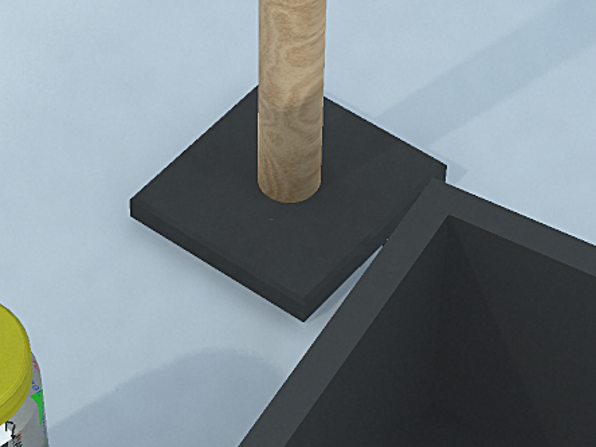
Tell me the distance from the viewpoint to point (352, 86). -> 1.093 m
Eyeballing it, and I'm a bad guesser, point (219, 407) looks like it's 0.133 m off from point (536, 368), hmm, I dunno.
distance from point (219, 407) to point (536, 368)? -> 0.137 m
